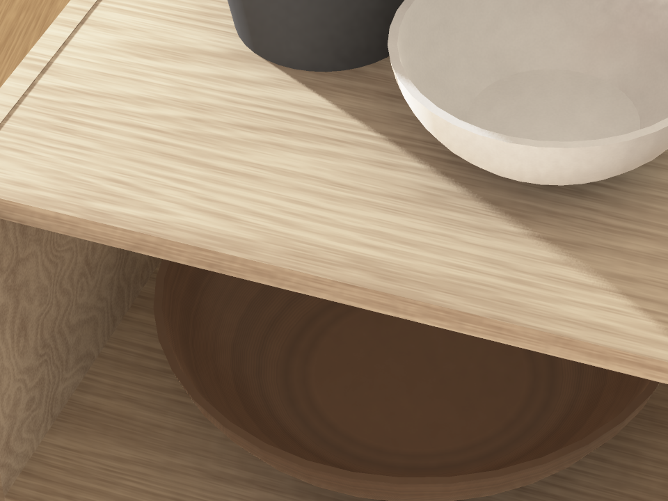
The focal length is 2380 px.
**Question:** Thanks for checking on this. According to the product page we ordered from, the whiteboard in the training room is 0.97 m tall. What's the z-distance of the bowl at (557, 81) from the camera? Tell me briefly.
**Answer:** That's 0.771 m.

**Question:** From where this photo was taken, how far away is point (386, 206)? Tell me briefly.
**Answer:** 0.733 m, roughly.

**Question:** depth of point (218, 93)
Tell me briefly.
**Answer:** Depth: 0.777 m.

